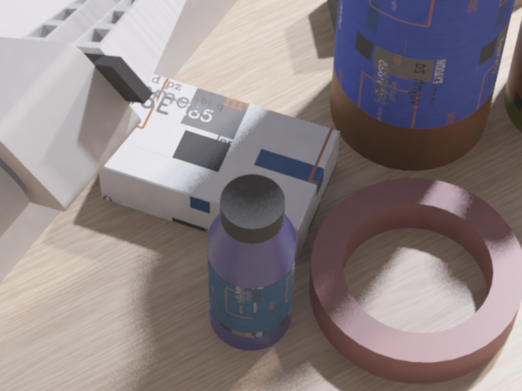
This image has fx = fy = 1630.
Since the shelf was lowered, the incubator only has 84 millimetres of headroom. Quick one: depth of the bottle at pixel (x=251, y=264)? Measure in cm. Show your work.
Physical span ~ 4.1 cm
Opposite edges: (208, 262), (294, 262)
Span in the image = 294 - 208 = 86 px
Distance = focal length * physical span / span in the image = 1630 * 4.1 / 86 = 77.7 cm
